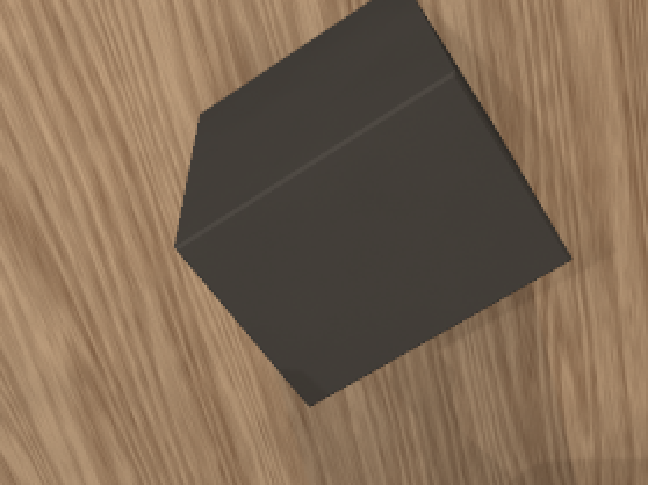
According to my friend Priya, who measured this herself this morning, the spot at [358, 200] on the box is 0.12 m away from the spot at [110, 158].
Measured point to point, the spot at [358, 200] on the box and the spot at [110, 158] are 0.12 m apart.
